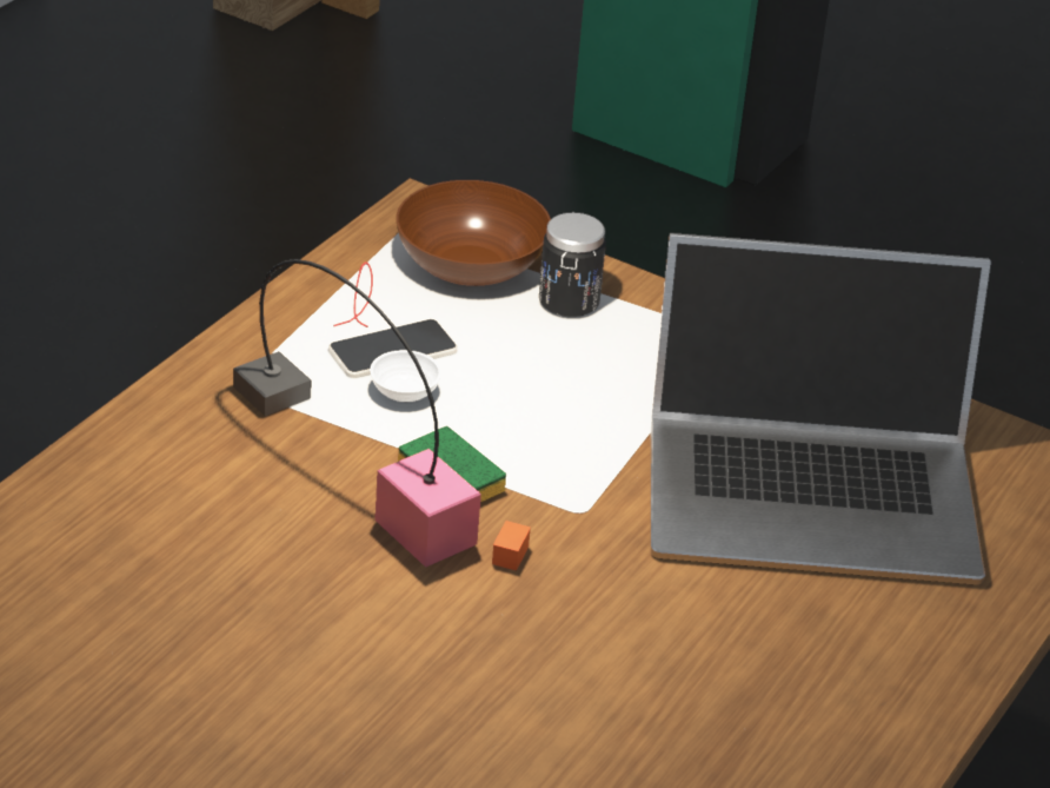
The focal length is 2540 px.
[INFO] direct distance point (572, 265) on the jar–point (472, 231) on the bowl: 0.7 feet
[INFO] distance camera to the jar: 10 feet
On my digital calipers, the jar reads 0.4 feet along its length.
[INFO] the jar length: 0.4 feet
